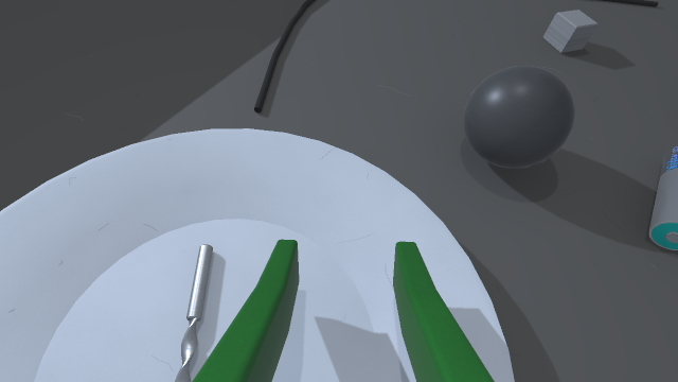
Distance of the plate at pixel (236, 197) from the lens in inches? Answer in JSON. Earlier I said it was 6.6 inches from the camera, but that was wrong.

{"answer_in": 7.5}

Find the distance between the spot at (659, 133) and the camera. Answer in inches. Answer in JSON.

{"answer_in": 10.2}

